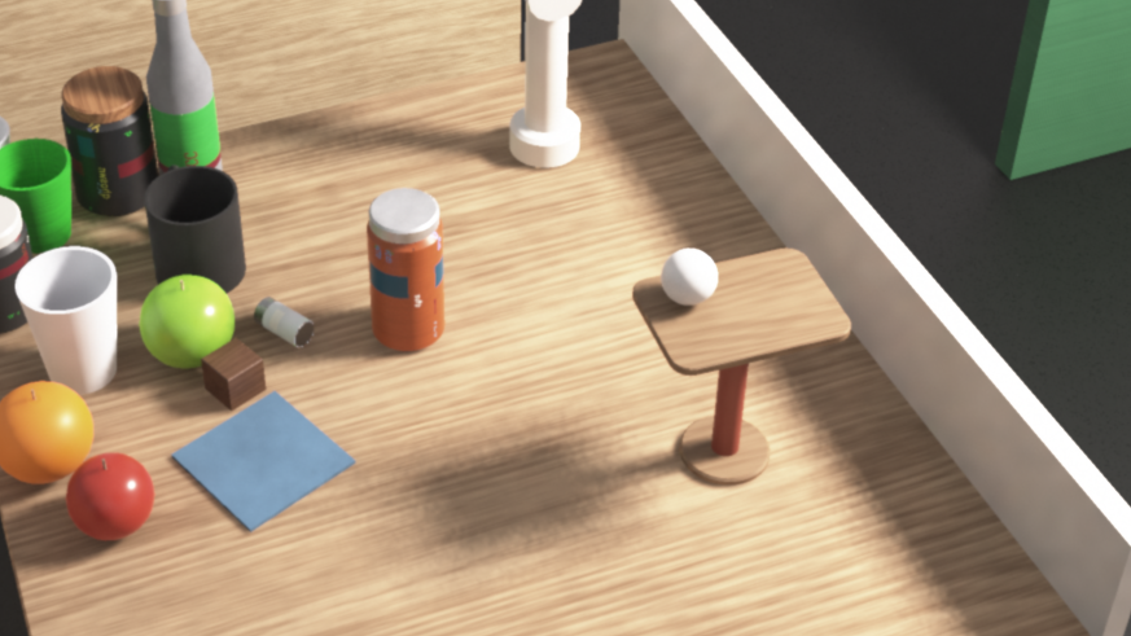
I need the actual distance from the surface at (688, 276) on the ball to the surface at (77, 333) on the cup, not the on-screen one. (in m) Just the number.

0.51

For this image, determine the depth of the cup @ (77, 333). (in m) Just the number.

1.55

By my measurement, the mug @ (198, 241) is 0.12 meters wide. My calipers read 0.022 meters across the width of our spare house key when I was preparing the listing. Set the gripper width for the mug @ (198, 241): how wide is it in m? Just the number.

0.12

